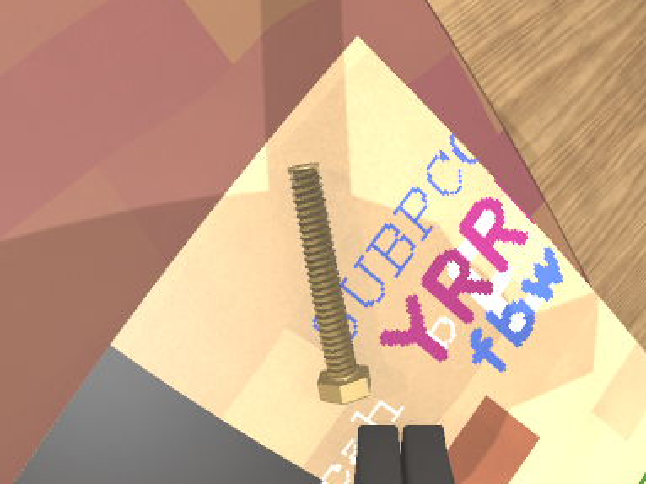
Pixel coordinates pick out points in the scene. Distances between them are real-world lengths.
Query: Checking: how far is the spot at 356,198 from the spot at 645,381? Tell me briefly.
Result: Approximately 10.6 cm.
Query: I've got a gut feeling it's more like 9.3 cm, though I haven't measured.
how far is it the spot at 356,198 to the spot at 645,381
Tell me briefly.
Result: About 10.6 cm apart.
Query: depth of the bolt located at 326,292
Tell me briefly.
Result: 10.9 cm.
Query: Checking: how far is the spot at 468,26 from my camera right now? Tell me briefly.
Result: Somewhere near 84.6 cm.
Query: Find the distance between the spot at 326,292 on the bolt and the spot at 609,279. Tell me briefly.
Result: 103.6 cm
